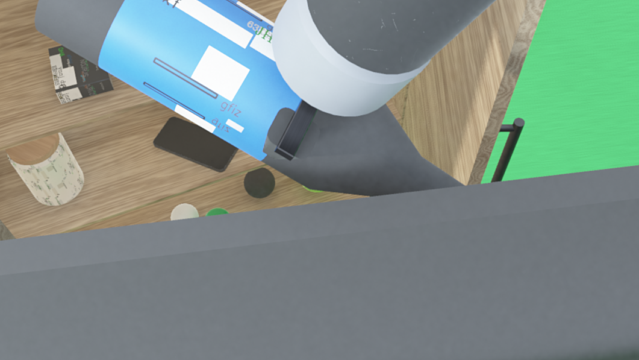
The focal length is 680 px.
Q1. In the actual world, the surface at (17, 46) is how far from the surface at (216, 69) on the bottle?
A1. 76.6 cm

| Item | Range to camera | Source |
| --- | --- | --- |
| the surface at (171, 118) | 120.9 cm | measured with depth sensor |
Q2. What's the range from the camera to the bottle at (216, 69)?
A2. 36.3 cm

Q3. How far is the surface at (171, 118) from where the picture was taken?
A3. 120.9 cm

